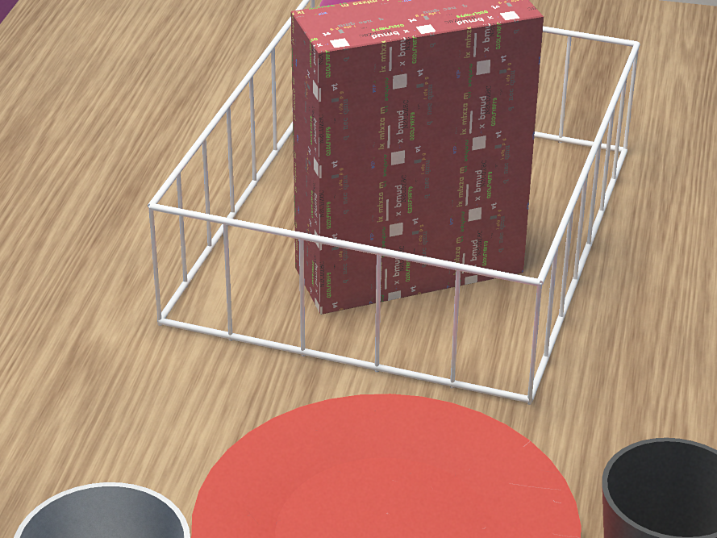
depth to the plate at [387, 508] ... 1.061 m
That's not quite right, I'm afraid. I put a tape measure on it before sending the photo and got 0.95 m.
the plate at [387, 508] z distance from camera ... 0.95 m
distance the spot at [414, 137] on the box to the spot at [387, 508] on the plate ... 0.229 m
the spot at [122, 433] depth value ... 1.004 m
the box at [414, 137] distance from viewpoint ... 1.04 m
